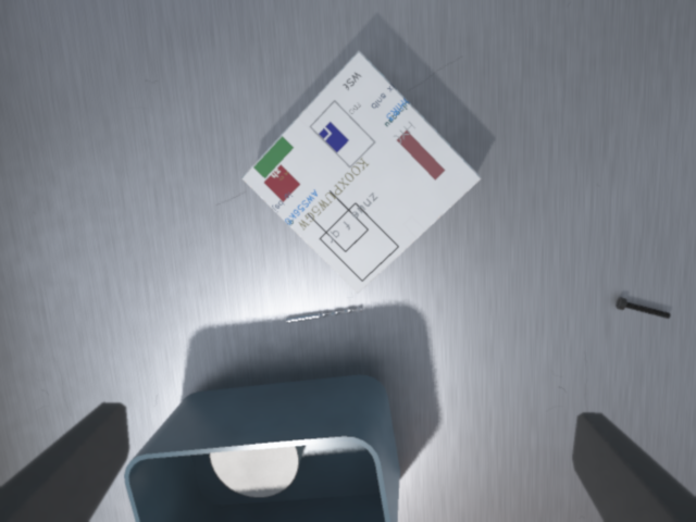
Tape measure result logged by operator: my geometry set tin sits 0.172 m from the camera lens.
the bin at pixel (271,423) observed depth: 0.327 m.
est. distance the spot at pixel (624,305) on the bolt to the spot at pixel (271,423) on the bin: 0.218 m.
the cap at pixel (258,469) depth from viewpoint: 0.37 m.
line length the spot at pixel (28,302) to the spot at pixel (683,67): 0.432 m.
